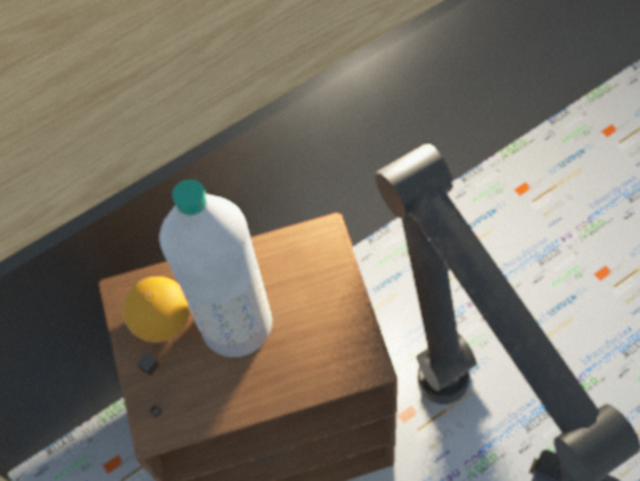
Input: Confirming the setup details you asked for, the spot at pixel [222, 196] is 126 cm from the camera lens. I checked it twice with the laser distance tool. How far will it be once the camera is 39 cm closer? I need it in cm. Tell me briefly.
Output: That would be 87 cm.
